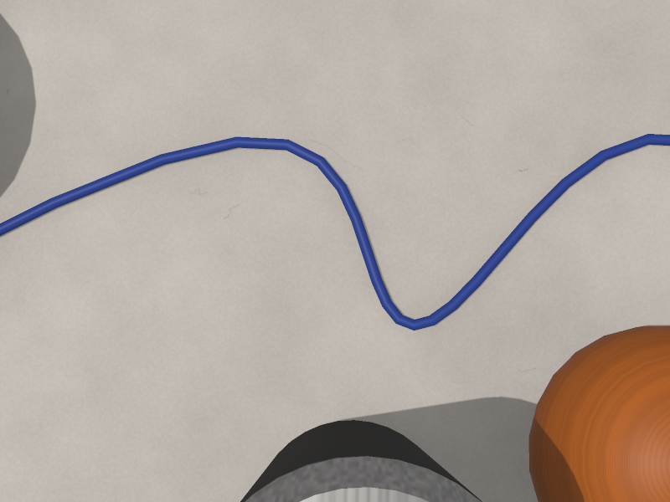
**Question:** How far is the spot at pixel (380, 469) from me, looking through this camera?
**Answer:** 14.6 cm

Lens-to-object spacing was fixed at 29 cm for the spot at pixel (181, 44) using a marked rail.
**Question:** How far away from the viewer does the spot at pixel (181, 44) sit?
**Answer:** 29 cm

